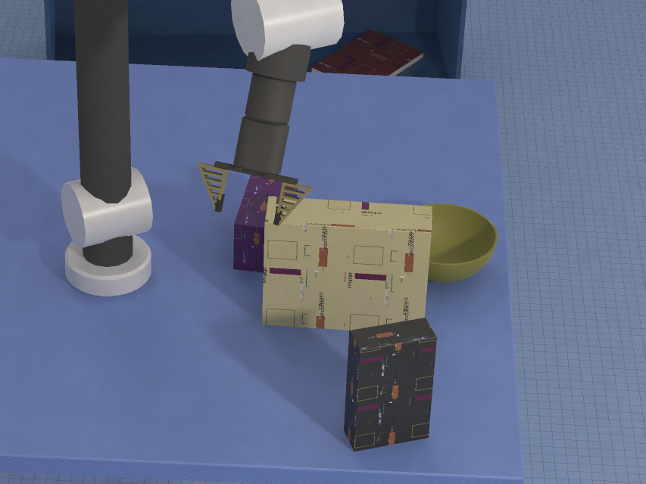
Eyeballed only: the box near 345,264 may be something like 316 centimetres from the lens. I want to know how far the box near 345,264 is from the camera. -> 281 centimetres
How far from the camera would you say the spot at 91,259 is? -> 292 centimetres
